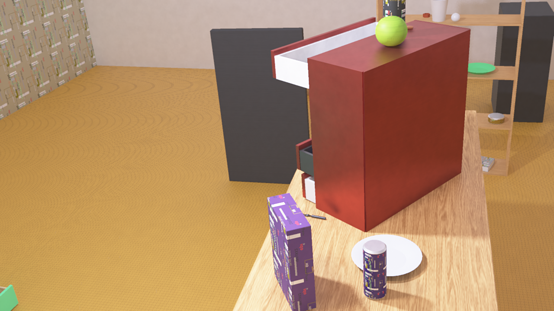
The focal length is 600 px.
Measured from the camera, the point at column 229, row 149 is 3.4 meters away.
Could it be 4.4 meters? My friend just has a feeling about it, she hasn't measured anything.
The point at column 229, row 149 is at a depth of 3.4 meters.
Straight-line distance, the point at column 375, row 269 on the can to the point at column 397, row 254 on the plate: 0.2 meters.
